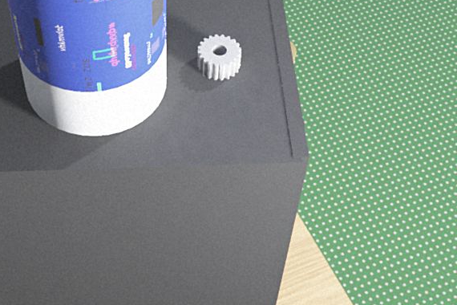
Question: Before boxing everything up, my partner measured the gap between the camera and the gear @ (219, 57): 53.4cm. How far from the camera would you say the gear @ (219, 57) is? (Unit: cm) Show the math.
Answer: Distance: about 53.4 cm (given)
There's nothing to calculate: the depth is 53.4 cm.
